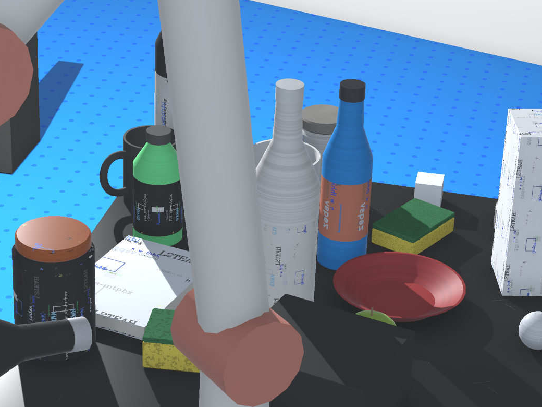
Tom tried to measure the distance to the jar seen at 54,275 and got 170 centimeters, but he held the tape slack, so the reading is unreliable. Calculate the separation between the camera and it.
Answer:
~178 centimeters
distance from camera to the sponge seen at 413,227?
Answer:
~209 centimeters
